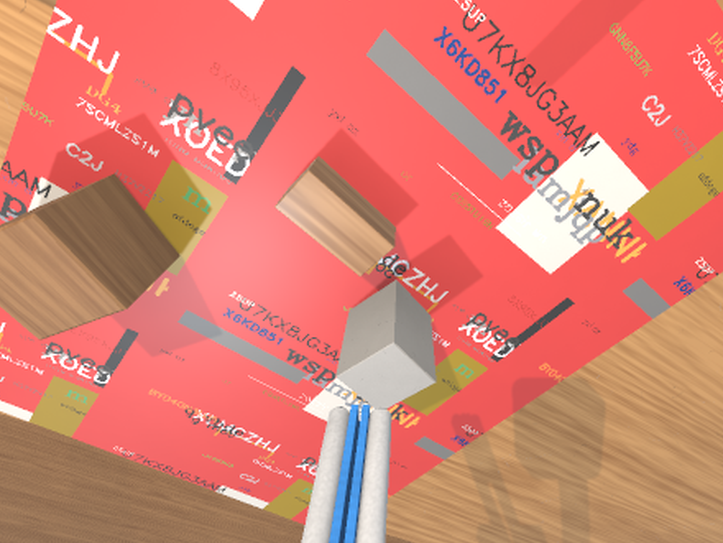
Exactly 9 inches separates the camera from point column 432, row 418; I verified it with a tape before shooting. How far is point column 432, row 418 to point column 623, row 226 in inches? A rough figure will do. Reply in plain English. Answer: I get 6 inches.
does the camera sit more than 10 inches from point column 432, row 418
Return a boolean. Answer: False
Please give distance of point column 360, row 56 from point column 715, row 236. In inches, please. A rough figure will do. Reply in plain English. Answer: It comes to 7 inches.
